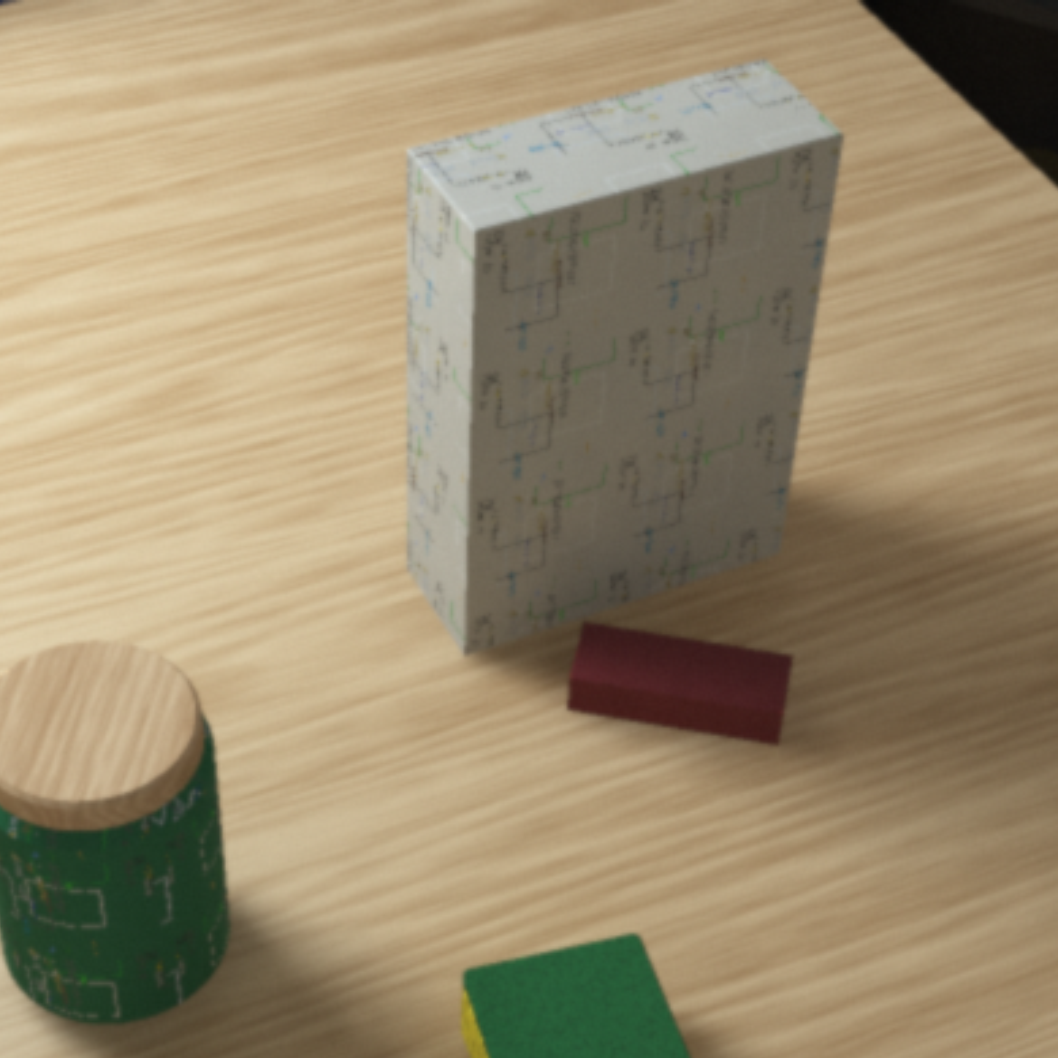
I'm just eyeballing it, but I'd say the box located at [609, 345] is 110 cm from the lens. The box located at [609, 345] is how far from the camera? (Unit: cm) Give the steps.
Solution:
Physical span ≈ 16.9 cm
Opposite edges: (408, 358), (807, 358)
Span in pixels = 807 - 408 = 399 px
Focal length ≈ 2340 px
Depth = focal length * physical span / span in pixels = 2340 * 16.9 / 399 = 99.1 cm
